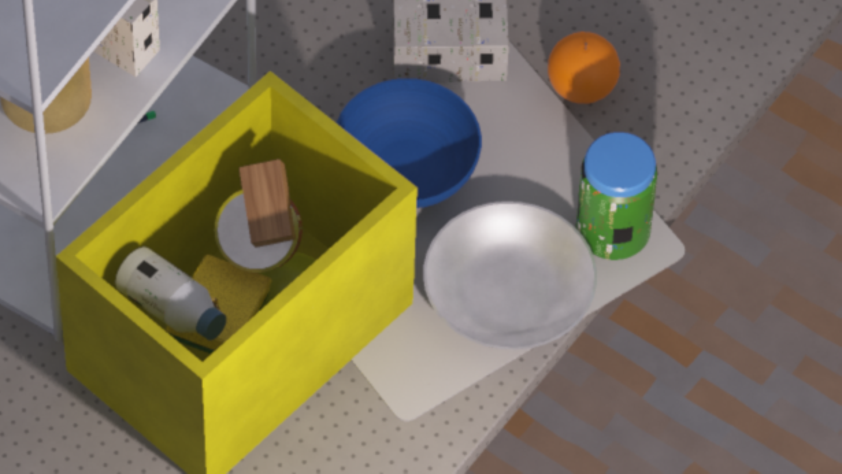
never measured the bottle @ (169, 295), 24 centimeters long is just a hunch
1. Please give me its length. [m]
0.12
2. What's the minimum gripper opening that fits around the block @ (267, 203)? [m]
0.05
